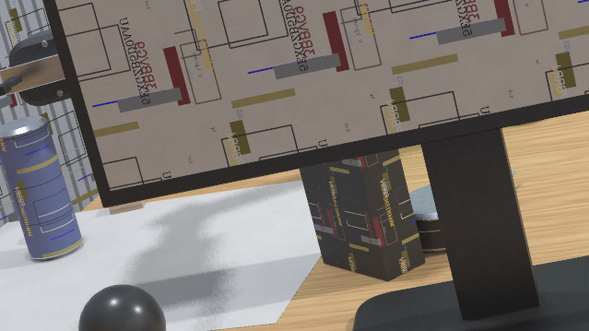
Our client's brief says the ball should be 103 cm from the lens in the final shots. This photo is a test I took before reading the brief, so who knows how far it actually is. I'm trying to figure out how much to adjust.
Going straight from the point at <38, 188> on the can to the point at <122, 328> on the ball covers 36 cm.
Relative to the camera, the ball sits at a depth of 114 cm.
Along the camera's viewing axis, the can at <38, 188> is 147 cm out.
